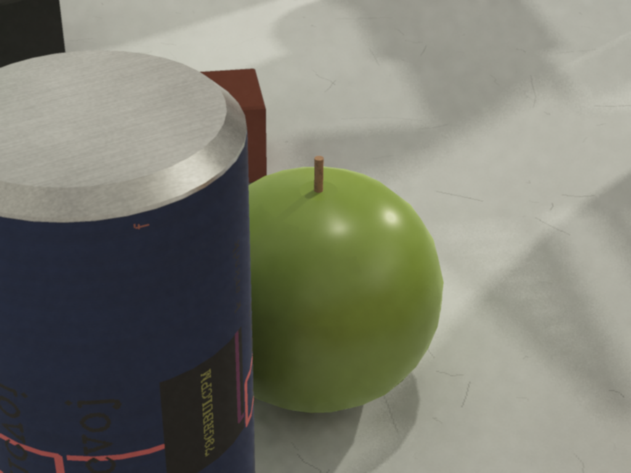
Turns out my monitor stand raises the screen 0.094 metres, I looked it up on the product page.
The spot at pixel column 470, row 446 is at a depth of 0.336 metres.
